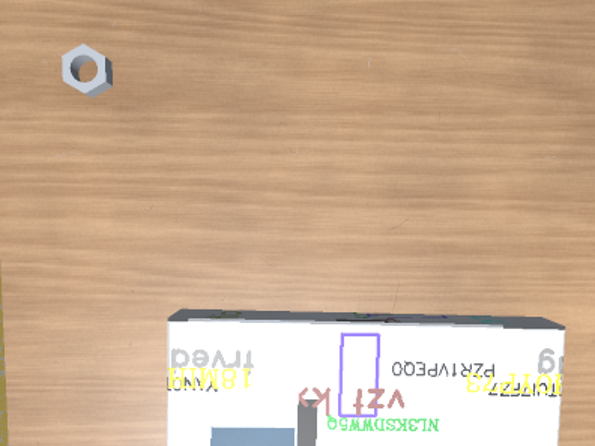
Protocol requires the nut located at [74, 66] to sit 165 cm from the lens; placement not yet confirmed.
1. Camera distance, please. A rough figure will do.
19 cm
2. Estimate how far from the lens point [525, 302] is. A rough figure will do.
19 cm
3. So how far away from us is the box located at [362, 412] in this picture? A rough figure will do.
17 cm
